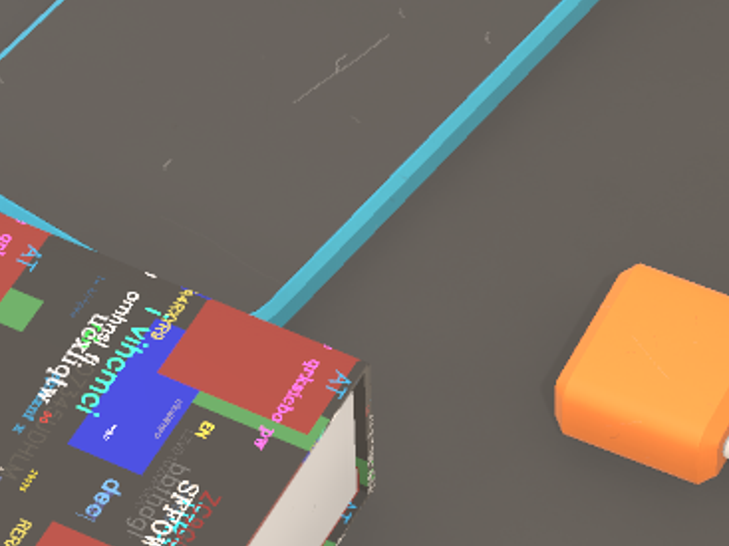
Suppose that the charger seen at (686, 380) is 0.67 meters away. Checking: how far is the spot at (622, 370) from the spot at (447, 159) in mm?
54 millimetres.
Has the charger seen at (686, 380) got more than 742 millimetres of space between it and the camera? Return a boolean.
False
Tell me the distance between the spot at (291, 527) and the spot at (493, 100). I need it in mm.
88 millimetres.
